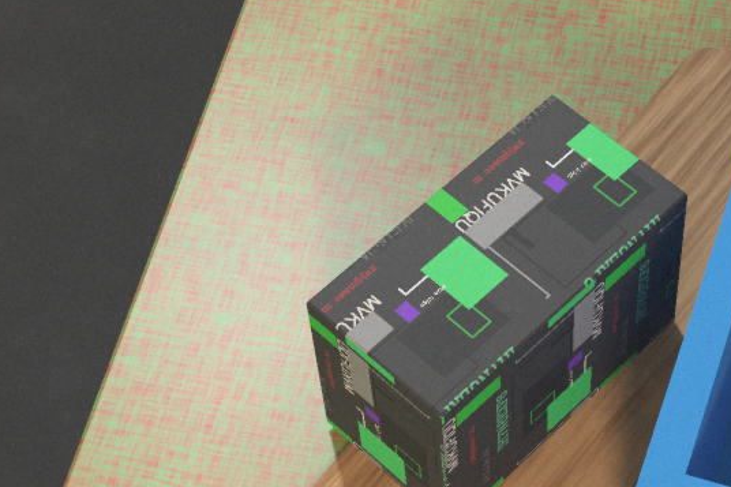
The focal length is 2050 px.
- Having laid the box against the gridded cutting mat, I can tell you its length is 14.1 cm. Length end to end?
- 14.1 cm.
